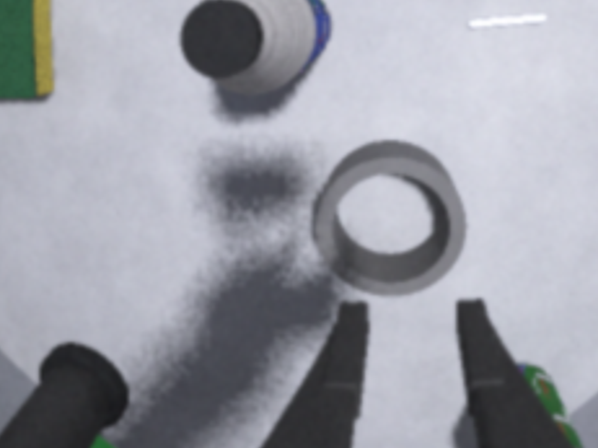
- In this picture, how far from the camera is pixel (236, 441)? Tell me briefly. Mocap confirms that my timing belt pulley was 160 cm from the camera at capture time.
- Maybe 50.2 cm.
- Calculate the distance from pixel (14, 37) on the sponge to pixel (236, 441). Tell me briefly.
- Straight line: 39.1 cm.
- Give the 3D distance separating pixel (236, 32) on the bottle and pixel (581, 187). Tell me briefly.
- I'd say 29.6 cm.
